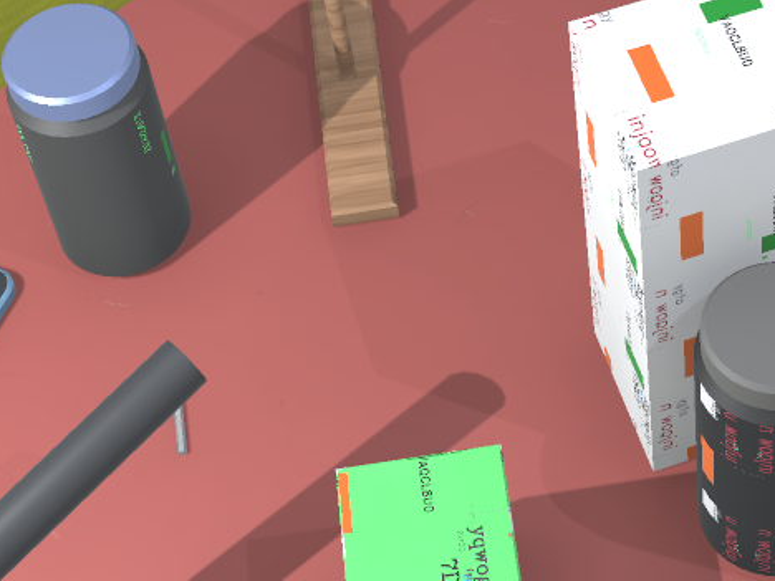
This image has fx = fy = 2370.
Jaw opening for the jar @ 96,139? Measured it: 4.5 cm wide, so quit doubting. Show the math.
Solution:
Real size = 4.5 cm (given)
No estimate is needed, so the answer is 4.5 cm.
